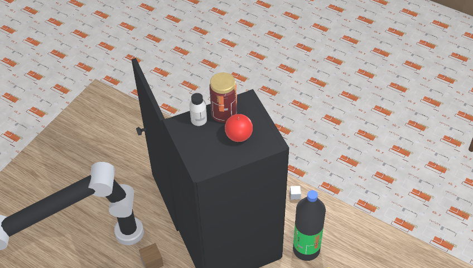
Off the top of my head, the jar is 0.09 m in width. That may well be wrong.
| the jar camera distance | 1.88 m |
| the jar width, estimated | 0.07 m |
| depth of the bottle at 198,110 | 1.91 m |
